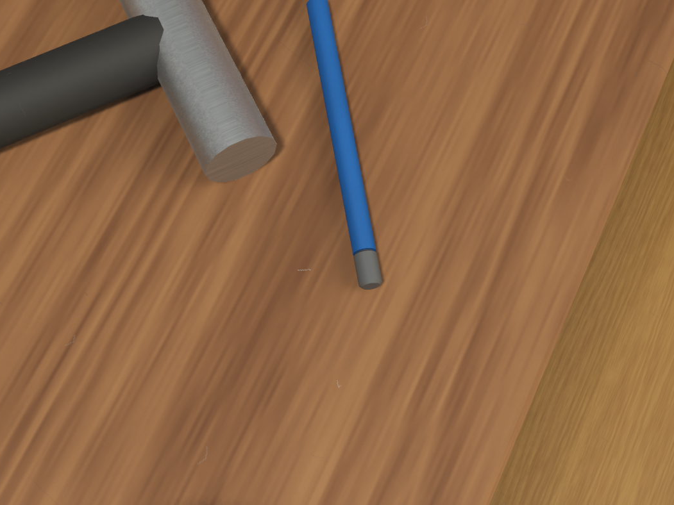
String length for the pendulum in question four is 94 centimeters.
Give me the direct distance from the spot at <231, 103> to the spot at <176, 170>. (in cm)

3.6 cm

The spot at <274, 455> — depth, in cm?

39.8 cm

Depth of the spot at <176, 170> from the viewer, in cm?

43.7 cm

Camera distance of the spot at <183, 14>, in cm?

43.1 cm

